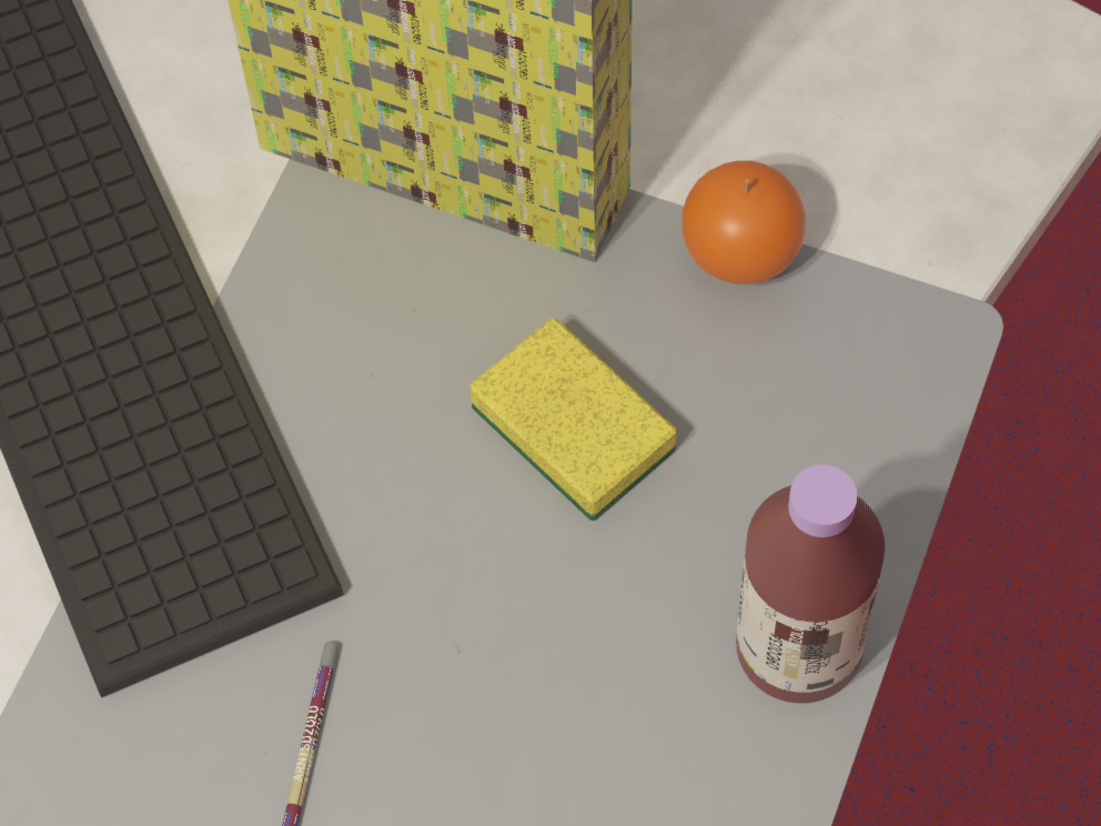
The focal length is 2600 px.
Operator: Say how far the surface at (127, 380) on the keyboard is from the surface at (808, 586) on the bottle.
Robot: around 400 mm
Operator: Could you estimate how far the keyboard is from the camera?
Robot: around 1363 mm
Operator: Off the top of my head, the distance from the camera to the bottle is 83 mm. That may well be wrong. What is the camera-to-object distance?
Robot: around 1190 mm
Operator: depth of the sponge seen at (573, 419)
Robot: around 1348 mm
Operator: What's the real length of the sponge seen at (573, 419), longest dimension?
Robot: around 98 mm
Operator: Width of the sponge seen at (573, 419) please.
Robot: around 64 mm
